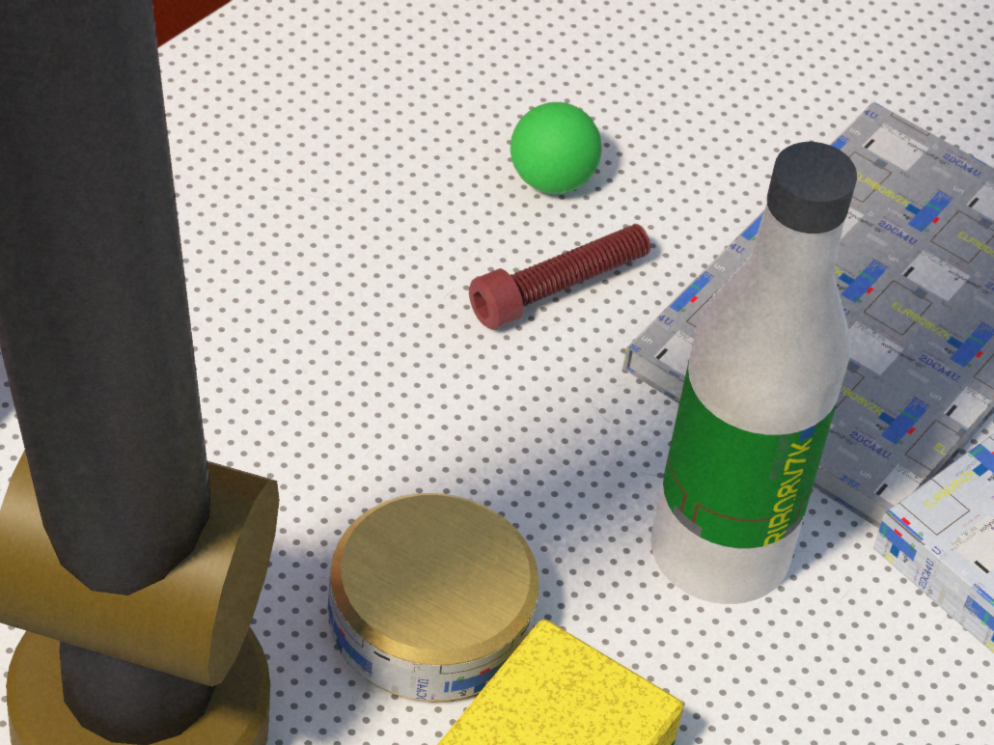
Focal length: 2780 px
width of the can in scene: 84 millimeters.
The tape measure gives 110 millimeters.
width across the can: 110 millimeters.
